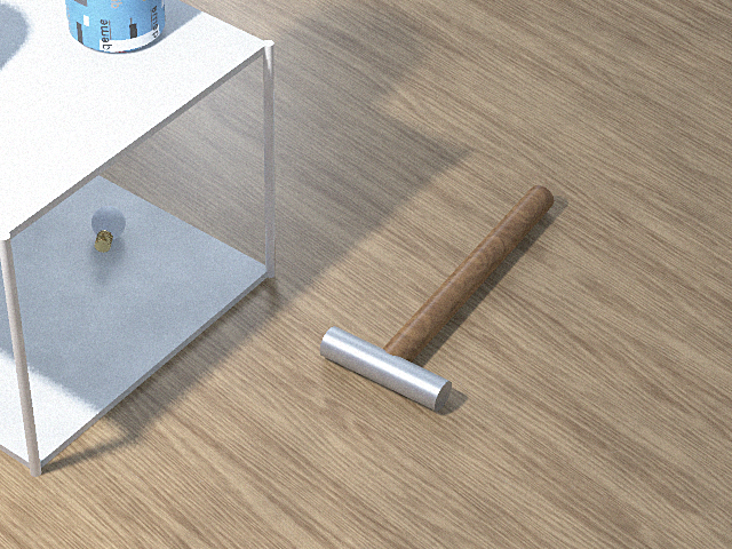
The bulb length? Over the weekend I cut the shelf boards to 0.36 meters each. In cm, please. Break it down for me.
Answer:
Distance from the camera ≈ 164.4 cm
Opposite edges: (108, 206), (108, 251)
Apparent size = 251 - 206 = 45 px
Focal length ≈ 1920 px
Actual size = distance from the camera × apparent size / focal length = 164.4 × 45 / 1920 = 3.9 cm
